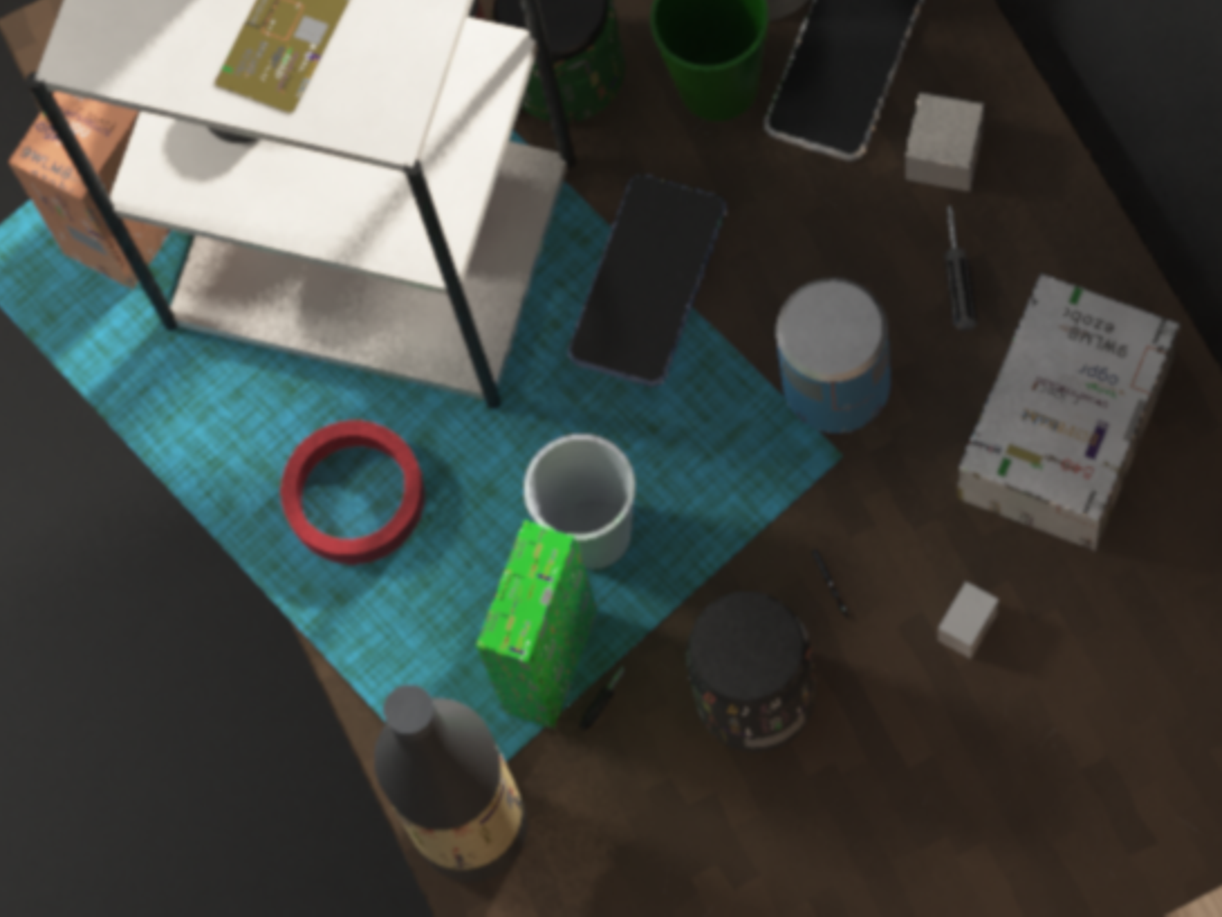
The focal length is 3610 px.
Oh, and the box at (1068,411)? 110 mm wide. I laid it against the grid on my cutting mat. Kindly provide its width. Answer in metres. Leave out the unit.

0.11

